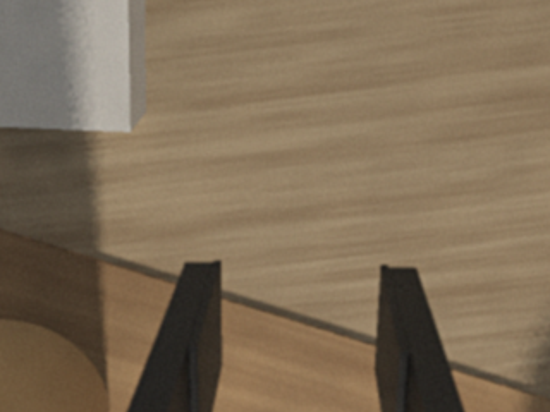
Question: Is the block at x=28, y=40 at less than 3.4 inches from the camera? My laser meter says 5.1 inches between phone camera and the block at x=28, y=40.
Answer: no

